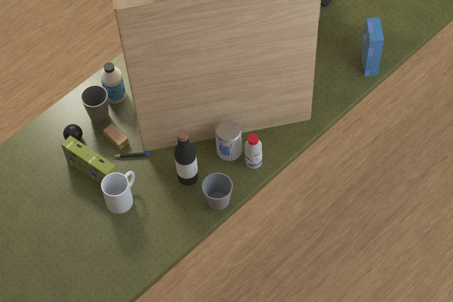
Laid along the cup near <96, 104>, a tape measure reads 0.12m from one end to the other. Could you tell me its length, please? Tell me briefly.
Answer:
That's given as 0.12m.
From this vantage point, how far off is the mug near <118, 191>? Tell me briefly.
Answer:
2.68m from the camera.
